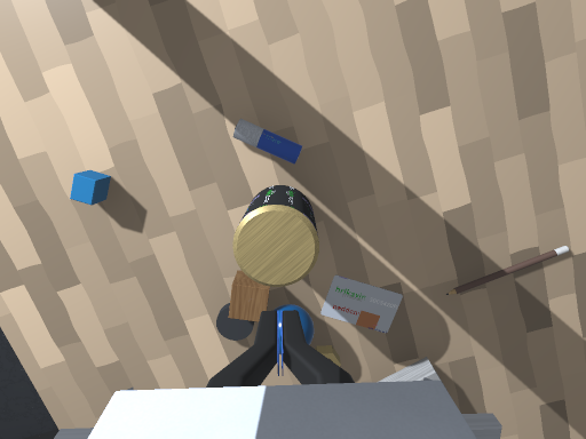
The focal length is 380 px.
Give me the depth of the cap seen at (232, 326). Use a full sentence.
In camera coordinates, the cap seen at (232, 326) has a depth of 445 millimeters.
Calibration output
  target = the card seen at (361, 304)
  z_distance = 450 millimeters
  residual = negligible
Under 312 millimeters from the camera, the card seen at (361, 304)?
no
